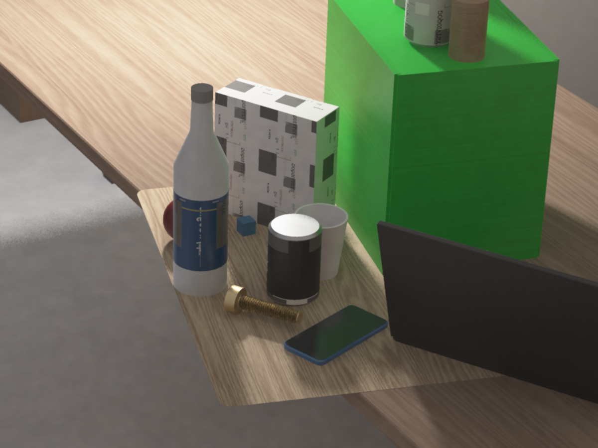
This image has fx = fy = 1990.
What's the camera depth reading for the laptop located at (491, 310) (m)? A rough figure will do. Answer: 2.5 meters
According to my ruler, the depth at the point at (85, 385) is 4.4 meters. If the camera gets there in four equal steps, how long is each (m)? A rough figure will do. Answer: 1.1 meters
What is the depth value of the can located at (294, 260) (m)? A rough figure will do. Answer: 3 meters
